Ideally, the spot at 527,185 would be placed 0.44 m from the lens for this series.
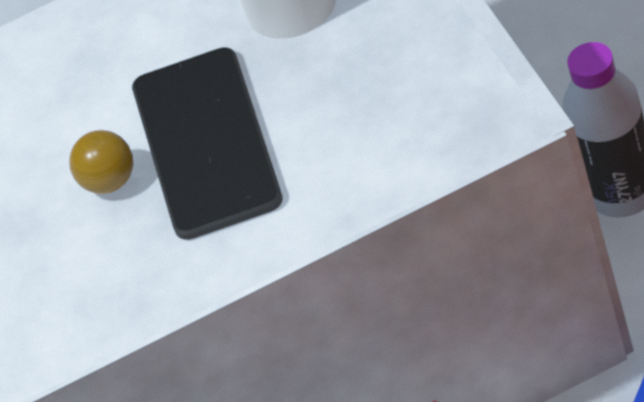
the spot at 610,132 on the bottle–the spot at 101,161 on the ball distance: 0.36 m
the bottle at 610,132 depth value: 2.32 m
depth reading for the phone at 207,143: 2.19 m
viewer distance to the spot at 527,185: 2.15 m
